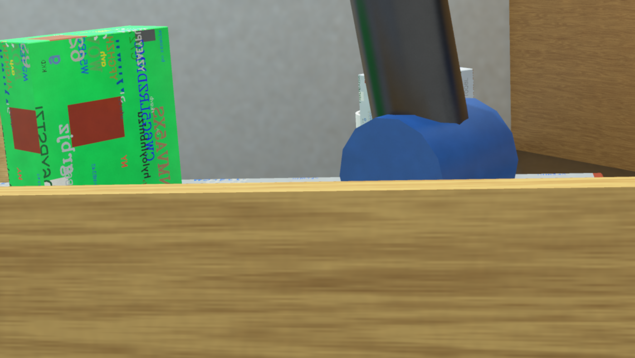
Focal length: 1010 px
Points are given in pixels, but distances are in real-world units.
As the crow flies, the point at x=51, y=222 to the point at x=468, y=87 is 62.5 cm.
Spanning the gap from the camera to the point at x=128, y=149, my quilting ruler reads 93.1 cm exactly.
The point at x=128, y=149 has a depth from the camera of 93.1 cm.
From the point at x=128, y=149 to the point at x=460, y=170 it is 31.7 cm.
